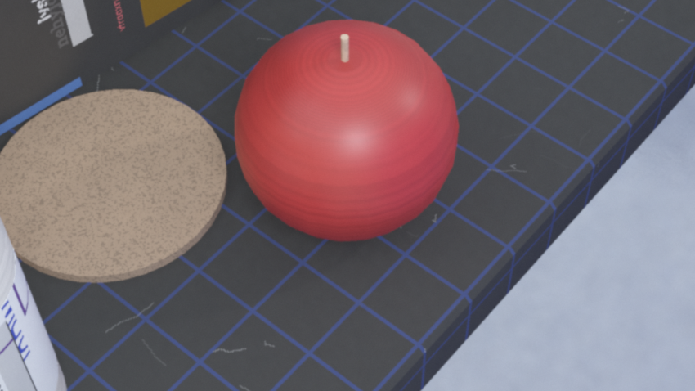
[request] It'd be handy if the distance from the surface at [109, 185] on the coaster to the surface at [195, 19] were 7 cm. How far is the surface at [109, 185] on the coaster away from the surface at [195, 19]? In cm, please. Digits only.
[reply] 9
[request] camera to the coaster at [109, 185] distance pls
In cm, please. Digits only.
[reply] 45
